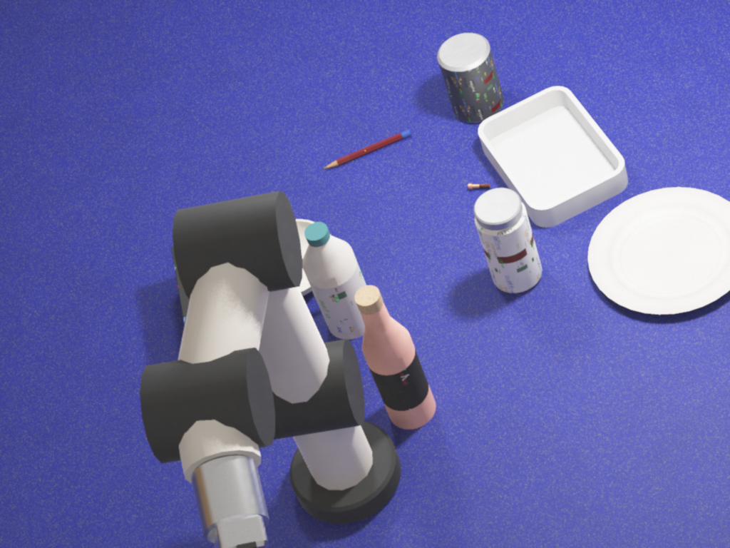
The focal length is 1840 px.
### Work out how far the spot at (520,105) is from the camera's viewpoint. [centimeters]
253 centimeters

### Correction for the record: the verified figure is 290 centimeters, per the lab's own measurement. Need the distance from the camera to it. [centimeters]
290 centimeters

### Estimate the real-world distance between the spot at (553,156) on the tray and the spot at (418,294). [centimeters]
32 centimeters

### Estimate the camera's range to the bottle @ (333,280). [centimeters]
264 centimeters

